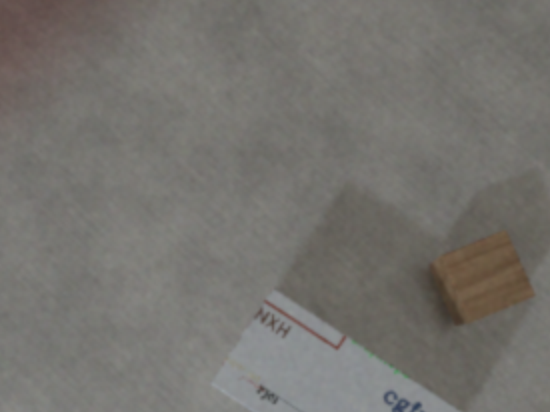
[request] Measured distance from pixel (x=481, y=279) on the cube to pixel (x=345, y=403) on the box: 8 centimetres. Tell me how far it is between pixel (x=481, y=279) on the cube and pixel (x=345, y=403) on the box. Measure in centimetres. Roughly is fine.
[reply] 8 centimetres
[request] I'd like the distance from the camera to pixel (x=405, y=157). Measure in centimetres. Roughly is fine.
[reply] ~33 centimetres
